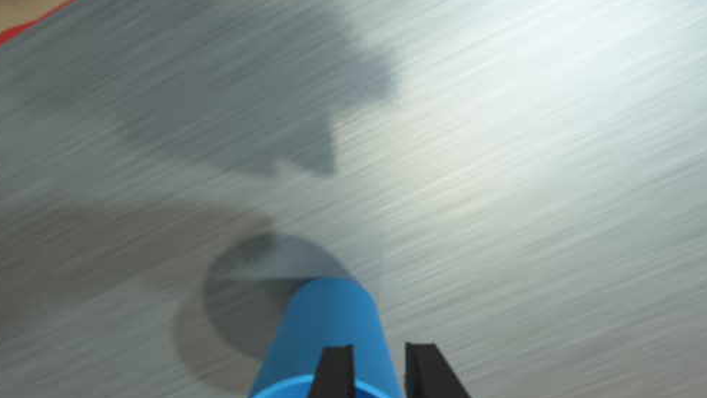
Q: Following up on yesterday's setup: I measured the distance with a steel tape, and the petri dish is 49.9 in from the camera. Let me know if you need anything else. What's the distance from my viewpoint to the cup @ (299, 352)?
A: 8.5 in
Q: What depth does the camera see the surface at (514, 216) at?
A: 10.7 in
